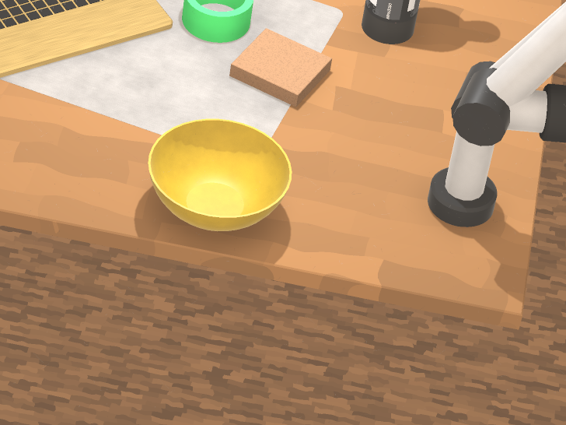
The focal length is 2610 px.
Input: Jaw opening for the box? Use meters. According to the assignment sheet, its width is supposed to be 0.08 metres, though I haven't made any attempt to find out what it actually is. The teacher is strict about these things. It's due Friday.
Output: 0.11
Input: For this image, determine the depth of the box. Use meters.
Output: 3.64
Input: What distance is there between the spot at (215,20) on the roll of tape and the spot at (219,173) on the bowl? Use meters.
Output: 0.28
